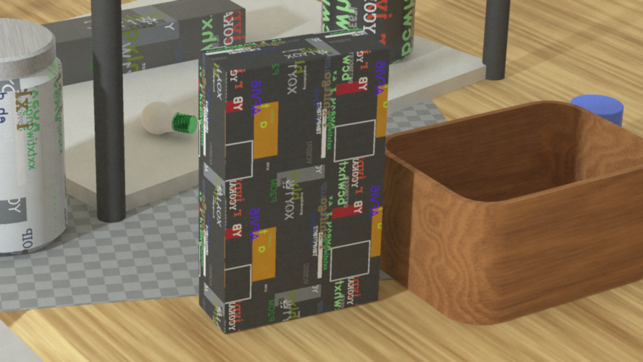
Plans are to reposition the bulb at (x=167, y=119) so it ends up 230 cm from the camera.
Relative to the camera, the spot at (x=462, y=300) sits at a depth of 103.7 cm.
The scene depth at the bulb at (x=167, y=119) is 124.8 cm.
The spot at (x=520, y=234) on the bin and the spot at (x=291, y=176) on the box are 14.2 cm apart.
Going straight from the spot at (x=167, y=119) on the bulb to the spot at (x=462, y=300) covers 31.1 cm.
